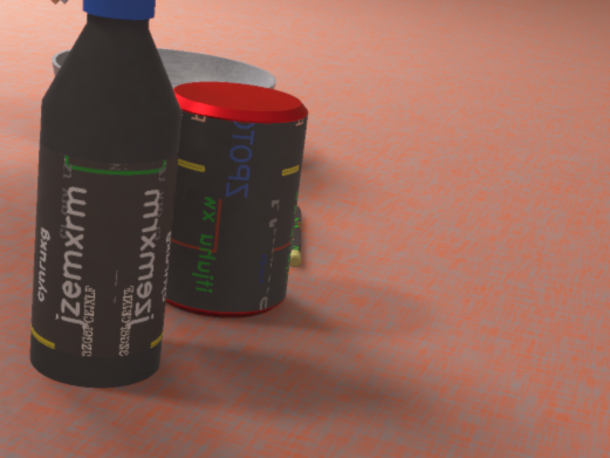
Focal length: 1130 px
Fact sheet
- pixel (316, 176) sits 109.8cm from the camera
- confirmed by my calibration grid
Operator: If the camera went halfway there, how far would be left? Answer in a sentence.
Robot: It works out to 54.9cm.
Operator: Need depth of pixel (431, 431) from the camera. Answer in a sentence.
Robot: The scene depth at pixel (431, 431) is 62.4cm.
